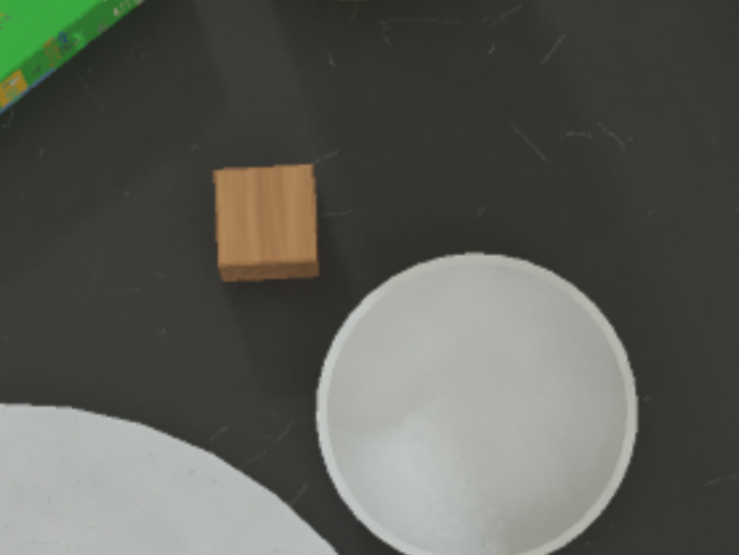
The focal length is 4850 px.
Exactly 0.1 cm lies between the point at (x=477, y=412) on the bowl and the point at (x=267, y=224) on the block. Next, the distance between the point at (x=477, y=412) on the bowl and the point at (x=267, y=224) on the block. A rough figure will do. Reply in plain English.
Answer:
That 0.1 cm doesn't fit this picture. I'd estimate 0.1 m.
